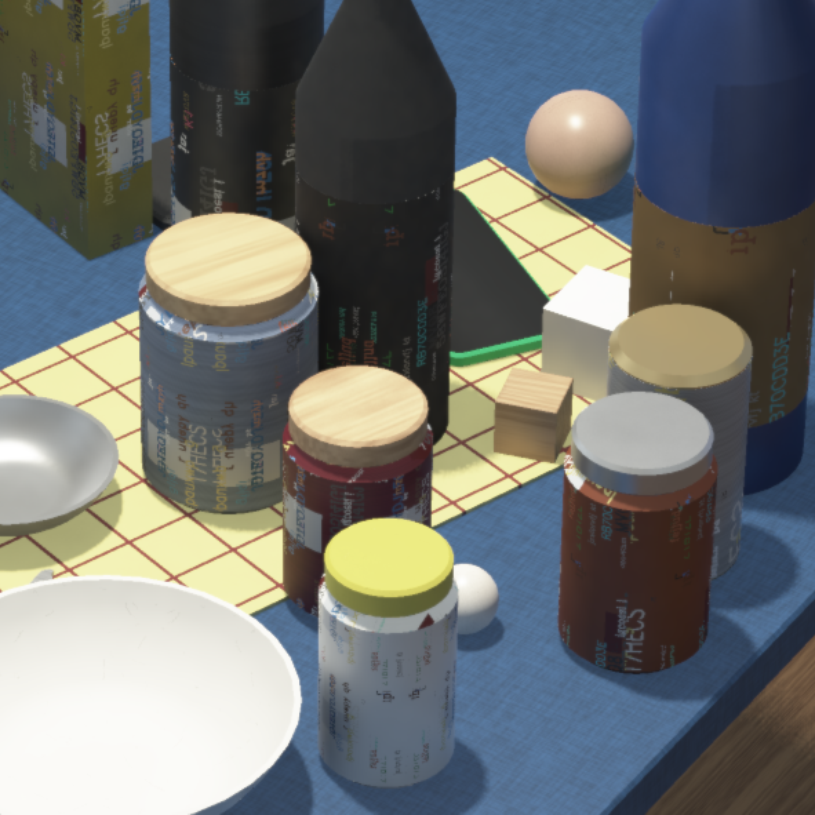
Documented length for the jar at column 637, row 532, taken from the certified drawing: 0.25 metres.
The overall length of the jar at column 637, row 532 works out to 0.25 metres.
